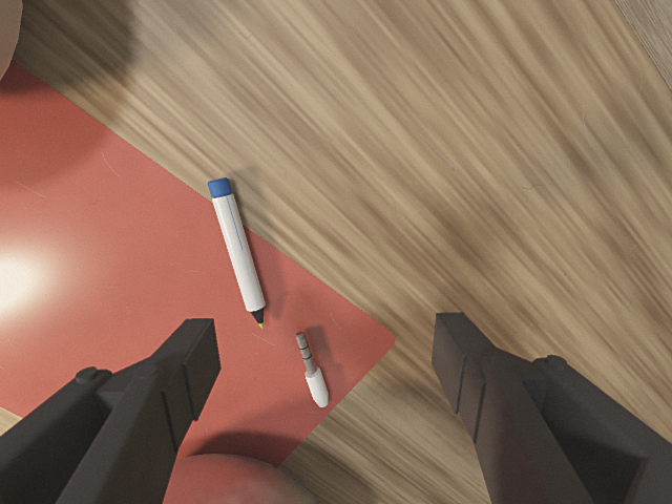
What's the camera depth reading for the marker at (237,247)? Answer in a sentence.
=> The distance between the lens and the marker at (237,247) is 18.4 cm.
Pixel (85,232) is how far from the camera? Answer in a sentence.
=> Relative to the camera, pixel (85,232) sits at a depth of 19 cm.
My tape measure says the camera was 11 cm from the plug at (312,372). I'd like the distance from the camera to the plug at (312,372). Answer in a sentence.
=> The camera is separated from the plug at (312,372) by 11 cm.
